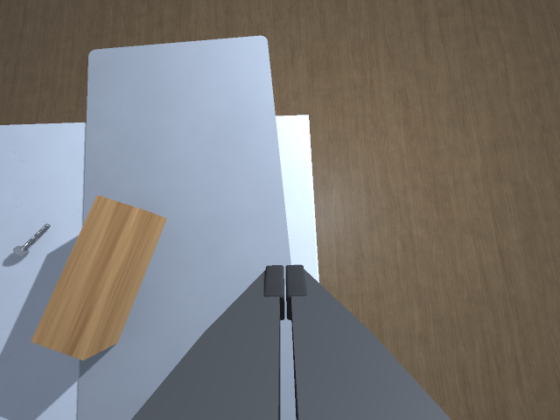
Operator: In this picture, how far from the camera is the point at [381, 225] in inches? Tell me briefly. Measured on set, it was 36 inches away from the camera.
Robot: The camera is separated from the point at [381, 225] by 36 inches.
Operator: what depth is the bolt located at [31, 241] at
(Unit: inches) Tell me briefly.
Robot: Relative to the camera, the bolt located at [31, 241] sits at a depth of 8.4 inches.
